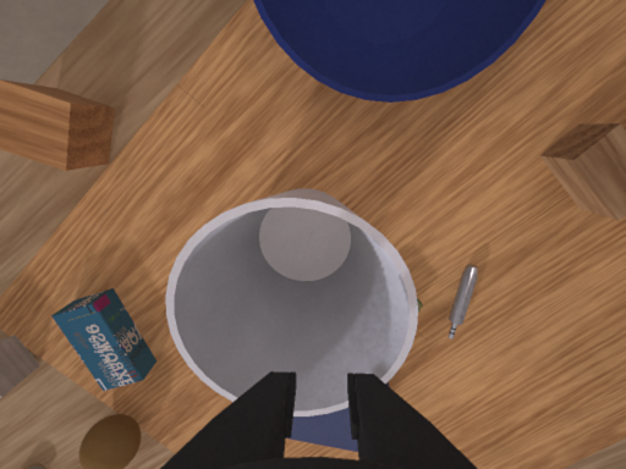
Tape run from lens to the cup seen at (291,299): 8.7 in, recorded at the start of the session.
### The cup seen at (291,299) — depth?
8.7 in.

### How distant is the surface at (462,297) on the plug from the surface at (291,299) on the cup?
5.1 in.

